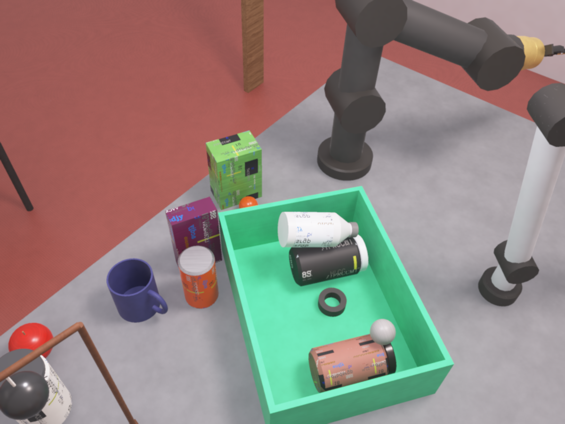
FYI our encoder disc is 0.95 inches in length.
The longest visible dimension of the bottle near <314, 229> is 6 inches.
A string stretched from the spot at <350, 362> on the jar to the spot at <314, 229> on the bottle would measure 10 inches.
